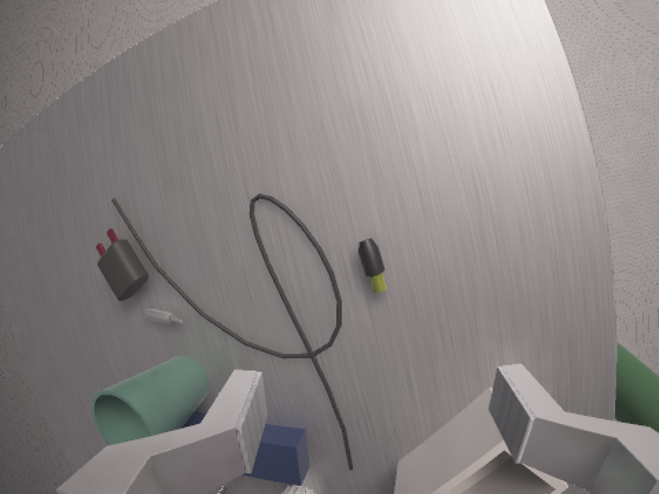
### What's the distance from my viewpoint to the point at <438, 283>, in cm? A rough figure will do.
26 cm

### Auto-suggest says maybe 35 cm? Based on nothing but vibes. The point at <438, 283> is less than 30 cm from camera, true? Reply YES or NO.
YES

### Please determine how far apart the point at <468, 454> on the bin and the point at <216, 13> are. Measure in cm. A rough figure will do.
39 cm

